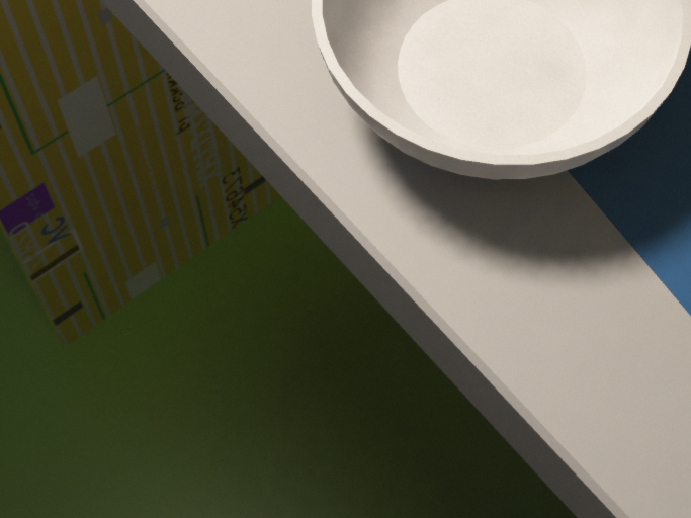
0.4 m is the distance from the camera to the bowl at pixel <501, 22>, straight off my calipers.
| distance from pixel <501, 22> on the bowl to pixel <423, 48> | 0.027 m |
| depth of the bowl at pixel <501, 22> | 0.4 m |
